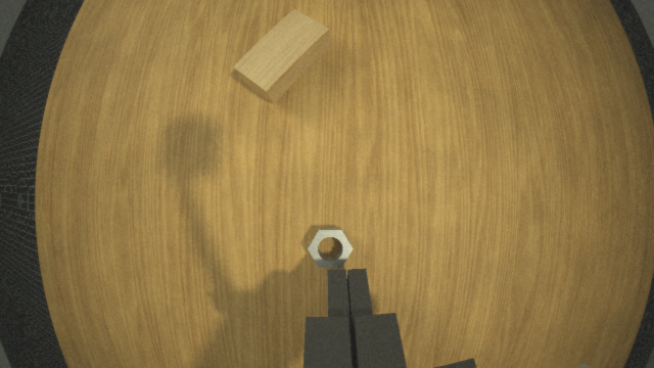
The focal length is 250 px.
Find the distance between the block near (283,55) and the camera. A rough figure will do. 16 cm
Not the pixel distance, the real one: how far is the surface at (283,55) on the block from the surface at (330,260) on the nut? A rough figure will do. 14 cm
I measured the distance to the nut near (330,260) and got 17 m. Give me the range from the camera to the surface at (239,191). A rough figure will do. 18 cm
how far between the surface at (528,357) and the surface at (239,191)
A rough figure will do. 33 cm
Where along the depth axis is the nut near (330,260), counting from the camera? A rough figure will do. I think there's been a mix-up: it looks like 17 cm, not 17 m.
